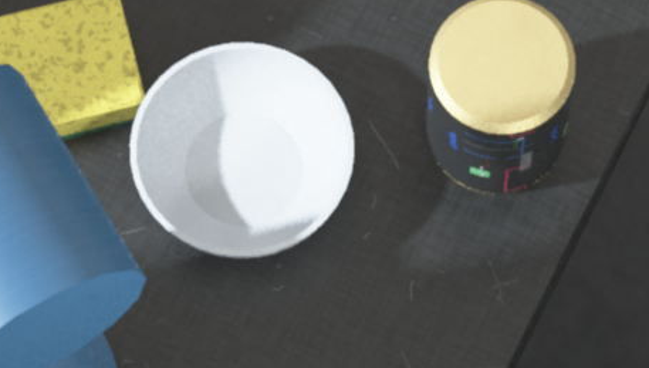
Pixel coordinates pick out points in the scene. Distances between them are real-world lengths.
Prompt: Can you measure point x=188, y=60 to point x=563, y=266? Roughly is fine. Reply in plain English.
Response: Around 0.2 m.

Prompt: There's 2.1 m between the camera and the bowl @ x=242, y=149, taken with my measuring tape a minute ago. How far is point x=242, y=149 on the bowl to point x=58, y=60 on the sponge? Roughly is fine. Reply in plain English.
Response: It comes to 0.1 m.

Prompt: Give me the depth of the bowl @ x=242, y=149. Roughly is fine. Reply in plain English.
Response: Depth: 2.1 m.

